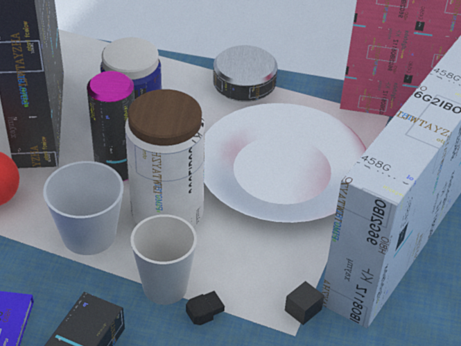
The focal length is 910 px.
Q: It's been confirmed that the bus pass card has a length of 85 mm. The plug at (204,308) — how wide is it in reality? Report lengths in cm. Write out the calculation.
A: Distance ~ 96.0 cm
Endpoints: (188, 314), (221, 301)
Apparent size = sqrt((221 - 188)**2 + (314 - 301)**2) = 35 px
True size = distance * apparent size / focal length = 96.0 * 35 / 910 = 3.7 cm
